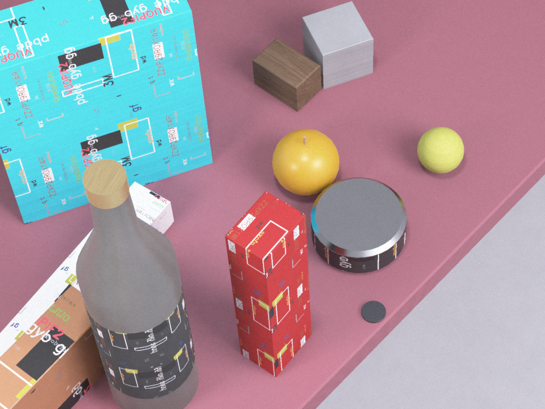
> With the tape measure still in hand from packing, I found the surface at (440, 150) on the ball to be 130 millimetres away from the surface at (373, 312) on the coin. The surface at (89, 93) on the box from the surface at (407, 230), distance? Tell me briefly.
Straight line: 249 millimetres.
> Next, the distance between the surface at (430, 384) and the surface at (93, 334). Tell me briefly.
Straight line: 846 millimetres.
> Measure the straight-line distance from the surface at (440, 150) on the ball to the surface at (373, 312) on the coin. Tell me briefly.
It comes to 130 millimetres.
